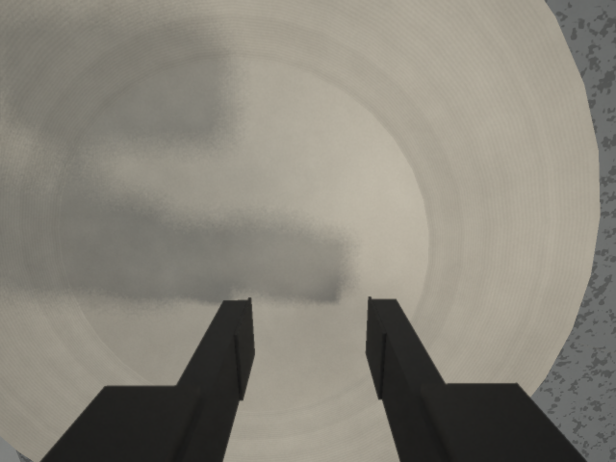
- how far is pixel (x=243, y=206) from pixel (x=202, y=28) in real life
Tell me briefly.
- Straight line: 60 millimeters.
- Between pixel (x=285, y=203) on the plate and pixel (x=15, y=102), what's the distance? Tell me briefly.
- That's roughly 96 millimeters.
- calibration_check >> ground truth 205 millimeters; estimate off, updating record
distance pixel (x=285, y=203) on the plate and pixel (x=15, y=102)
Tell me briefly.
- According to the information above, 205 millimeters.
